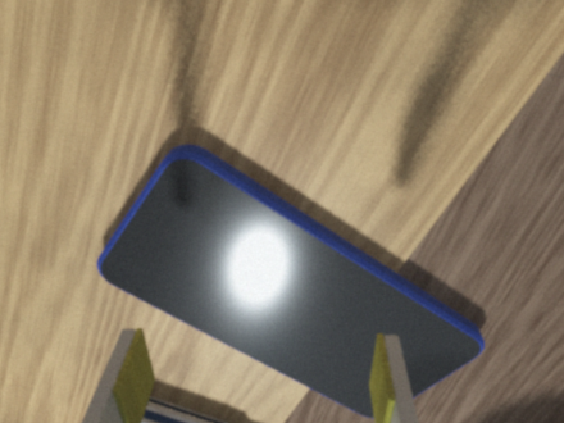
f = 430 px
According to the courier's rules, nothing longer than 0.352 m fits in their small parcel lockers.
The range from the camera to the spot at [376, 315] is 0.169 m.
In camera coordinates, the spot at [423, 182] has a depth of 0.144 m.
